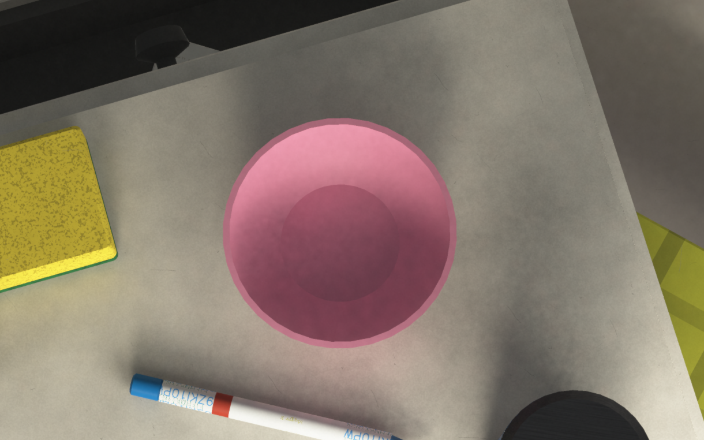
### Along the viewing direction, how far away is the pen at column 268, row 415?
About 1.041 m

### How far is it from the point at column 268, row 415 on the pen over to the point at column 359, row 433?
About 0.043 m

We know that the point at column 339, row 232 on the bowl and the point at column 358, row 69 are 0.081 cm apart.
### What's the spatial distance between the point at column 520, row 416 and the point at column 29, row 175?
About 0.266 m

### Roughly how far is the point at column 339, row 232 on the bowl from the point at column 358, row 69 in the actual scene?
That 0.081 cm doesn't fit this picture. I'd estimate 0.081 m.

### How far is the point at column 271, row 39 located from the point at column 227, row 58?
About 0.023 m

